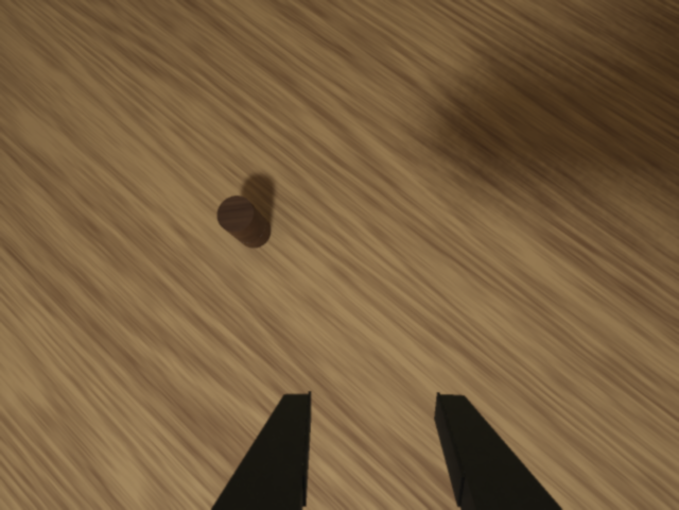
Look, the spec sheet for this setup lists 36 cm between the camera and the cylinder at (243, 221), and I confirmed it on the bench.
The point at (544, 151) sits 39.3 cm from the camera.
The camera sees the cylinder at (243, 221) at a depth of 36 cm.
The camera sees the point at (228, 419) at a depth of 37.9 cm.
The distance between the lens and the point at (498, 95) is 40.7 cm.
